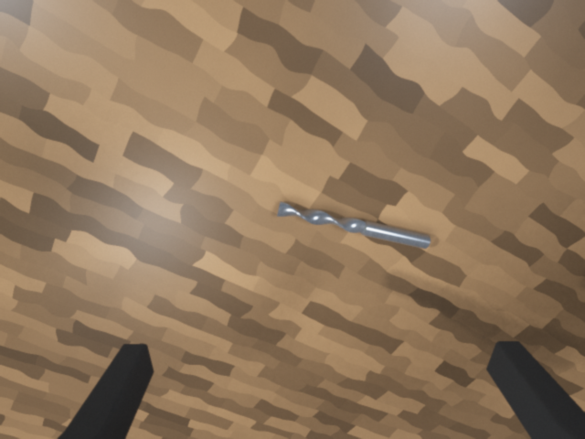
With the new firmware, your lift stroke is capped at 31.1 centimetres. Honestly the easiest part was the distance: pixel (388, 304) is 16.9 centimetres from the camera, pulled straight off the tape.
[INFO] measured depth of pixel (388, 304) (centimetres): 16.9
